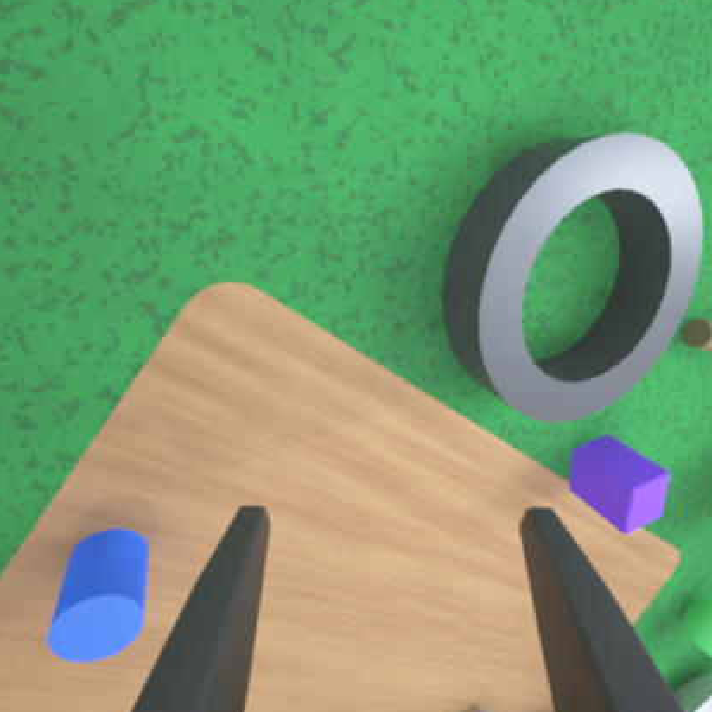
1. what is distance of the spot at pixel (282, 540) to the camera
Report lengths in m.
Approx. 0.182 m.
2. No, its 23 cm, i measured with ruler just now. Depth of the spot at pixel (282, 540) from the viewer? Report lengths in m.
0.23 m.
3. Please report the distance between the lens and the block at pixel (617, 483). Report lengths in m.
Approx. 0.262 m.
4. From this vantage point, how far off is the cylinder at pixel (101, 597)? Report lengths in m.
Approx. 0.166 m.
